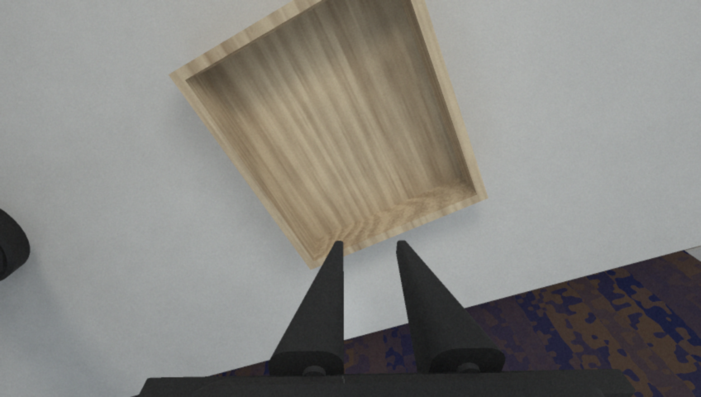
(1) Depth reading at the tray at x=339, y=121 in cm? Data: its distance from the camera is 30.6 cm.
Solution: 30.6 cm
